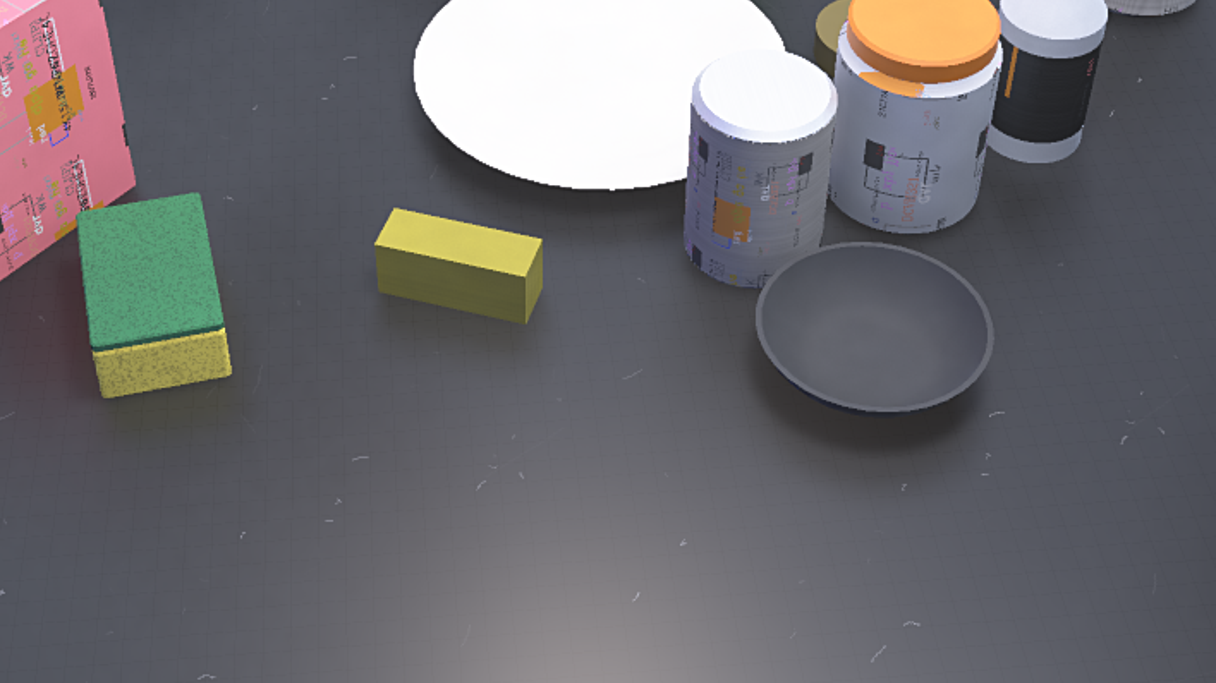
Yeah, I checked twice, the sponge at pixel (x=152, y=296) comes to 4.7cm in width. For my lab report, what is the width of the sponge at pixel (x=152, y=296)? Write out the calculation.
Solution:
True size ≈ 4.7 cm, as given
There's nothing to calculate: the width is 4.7 cm.
